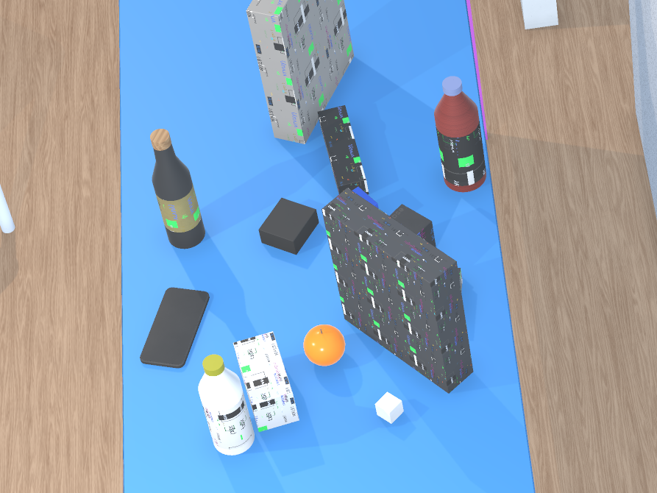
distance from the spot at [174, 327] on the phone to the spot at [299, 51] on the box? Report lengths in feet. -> 1.6 feet
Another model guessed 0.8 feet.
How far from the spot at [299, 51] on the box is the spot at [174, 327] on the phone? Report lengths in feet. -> 1.6 feet
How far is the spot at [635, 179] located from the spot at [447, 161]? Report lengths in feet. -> 4 feet
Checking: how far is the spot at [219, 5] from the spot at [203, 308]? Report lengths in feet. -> 2.2 feet
